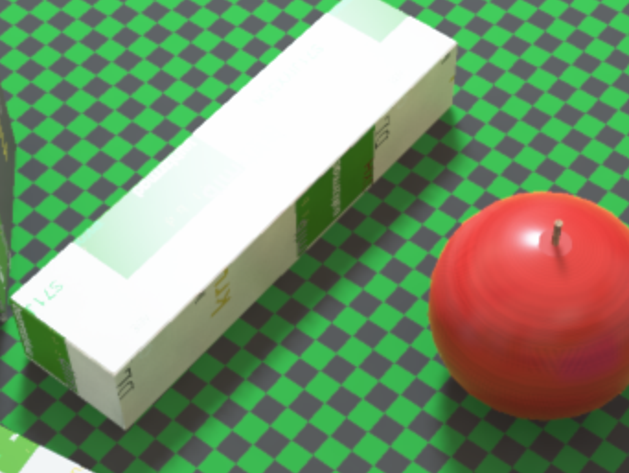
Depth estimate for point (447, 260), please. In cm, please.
50.7
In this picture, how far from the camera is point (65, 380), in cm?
53.8
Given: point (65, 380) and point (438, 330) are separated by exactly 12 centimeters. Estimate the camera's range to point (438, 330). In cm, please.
46.4
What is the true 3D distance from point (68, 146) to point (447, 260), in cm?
16.1
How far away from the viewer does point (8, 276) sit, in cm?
51.8
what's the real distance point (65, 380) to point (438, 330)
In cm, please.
12
